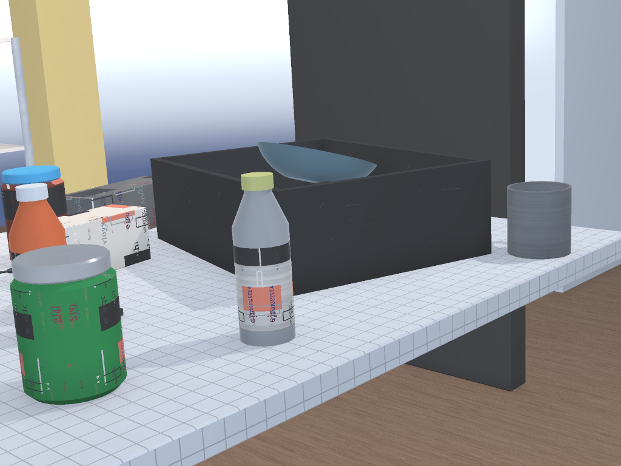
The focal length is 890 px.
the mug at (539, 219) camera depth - 107.9 centimeters
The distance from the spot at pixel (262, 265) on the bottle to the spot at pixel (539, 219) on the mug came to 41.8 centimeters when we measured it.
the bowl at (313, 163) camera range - 118.8 centimeters
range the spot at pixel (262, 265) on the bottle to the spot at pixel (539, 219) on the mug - 41.8 centimeters
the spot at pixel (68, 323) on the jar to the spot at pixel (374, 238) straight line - 43 centimeters
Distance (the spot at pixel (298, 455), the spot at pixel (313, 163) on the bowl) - 133.4 centimeters
